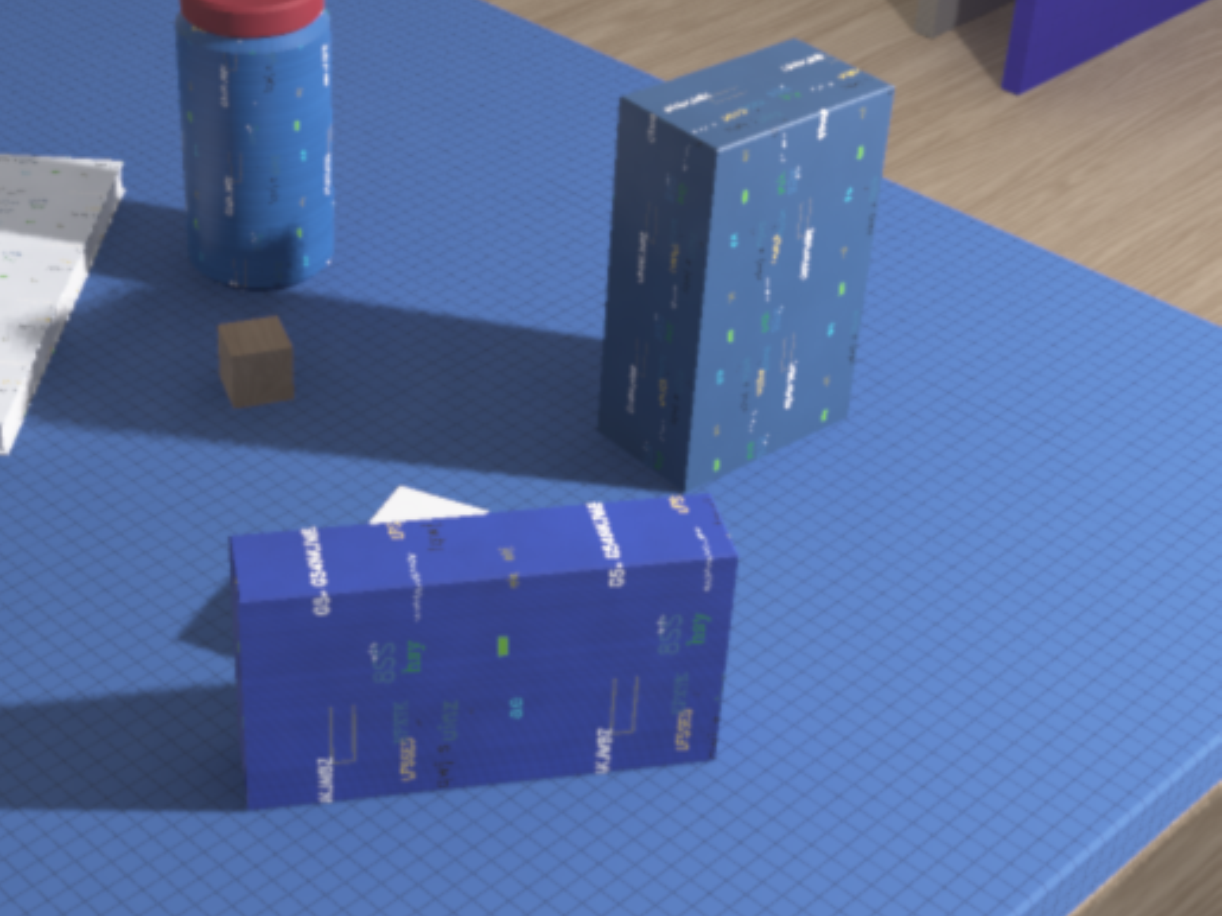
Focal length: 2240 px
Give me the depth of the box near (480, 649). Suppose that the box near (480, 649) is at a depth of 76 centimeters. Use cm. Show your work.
Depth = 76.0 cm (given)
So the depth is 76.0 cm.
